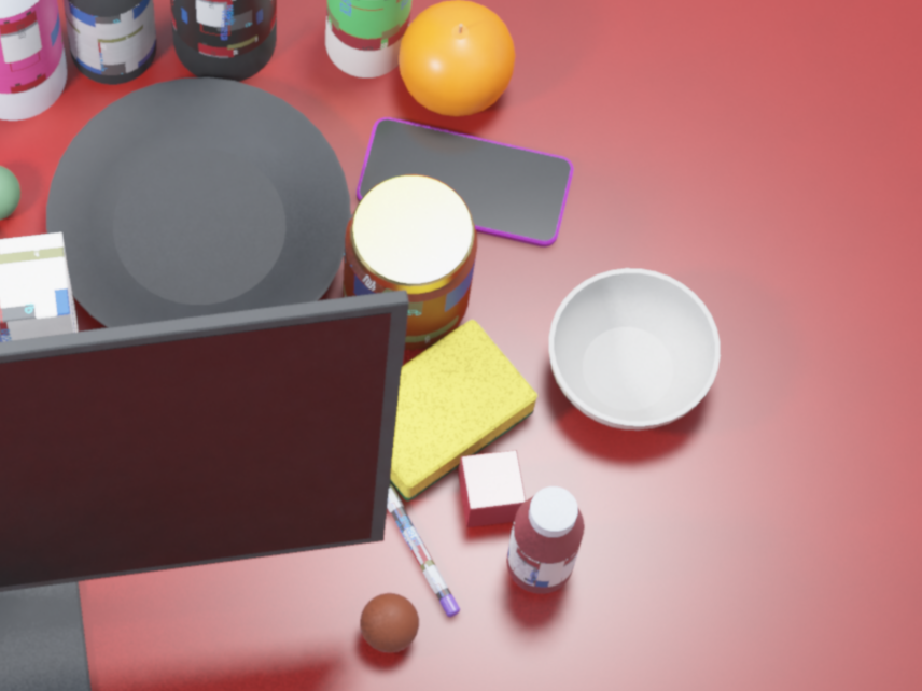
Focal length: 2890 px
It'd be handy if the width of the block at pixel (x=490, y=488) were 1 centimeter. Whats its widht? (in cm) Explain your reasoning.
Depth ≈ 193.7 cm
Edges: (461, 492), (523, 484)
Size in pixels = √((523 − 461)² + (492 − 484)²) = 63 px
Real size = depth × size in pixels ÷ focal length = 193.7 × 63 ÷ 2890 = 4.2 cm
